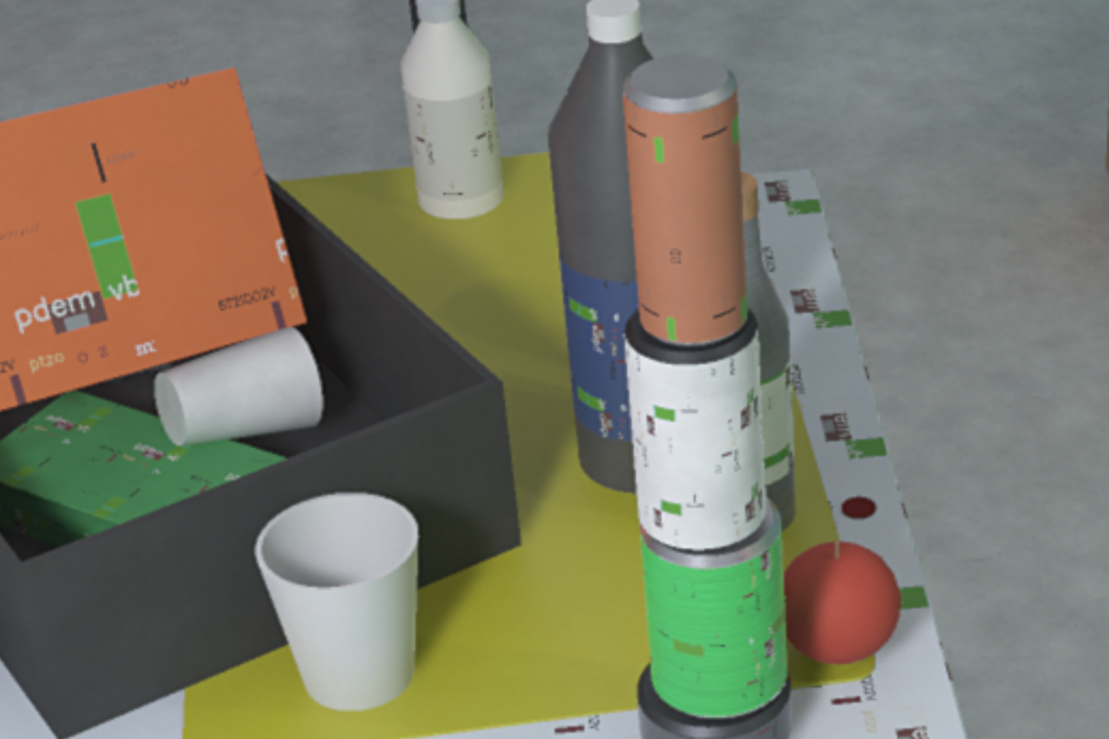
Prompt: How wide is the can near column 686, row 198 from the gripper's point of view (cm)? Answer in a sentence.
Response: It's about 5.1 centimeters across.

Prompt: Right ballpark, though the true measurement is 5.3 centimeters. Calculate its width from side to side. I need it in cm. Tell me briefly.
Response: 5.3 centimeters

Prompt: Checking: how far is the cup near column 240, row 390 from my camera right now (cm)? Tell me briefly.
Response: 163.6 centimeters.

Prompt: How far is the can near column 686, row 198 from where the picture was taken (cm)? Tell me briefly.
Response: Depth: 123.6 centimeters.

